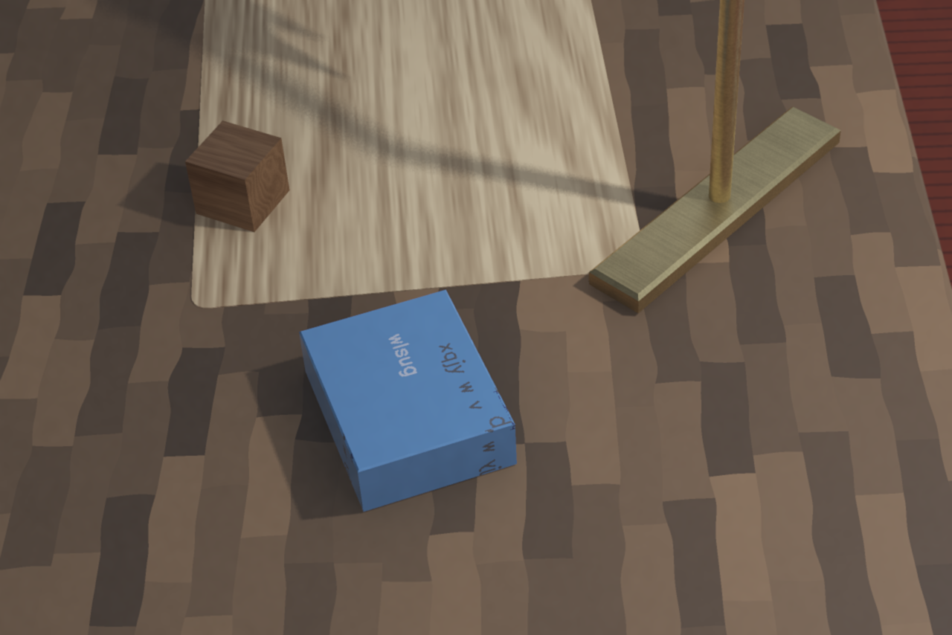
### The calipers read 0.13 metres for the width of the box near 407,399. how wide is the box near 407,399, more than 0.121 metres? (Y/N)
Y.

